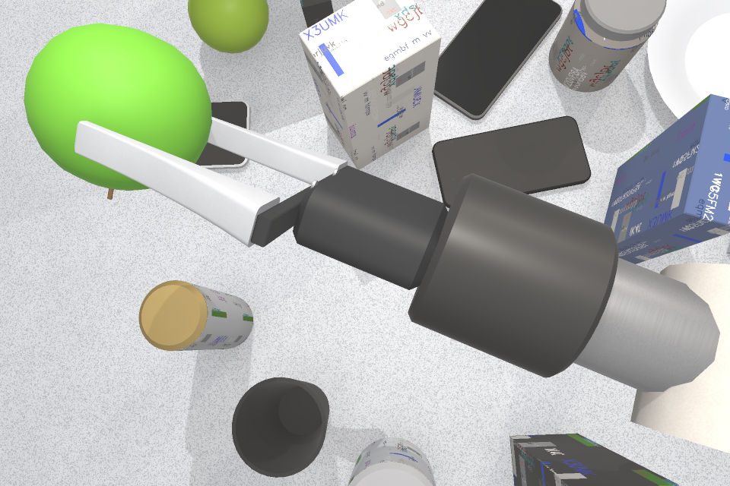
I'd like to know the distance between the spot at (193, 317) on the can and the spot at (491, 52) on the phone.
about 15.7in
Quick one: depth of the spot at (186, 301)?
about 15.3in
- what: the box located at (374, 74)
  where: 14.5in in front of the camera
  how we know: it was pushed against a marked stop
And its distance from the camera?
14.5in
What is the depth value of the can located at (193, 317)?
about 14.7in
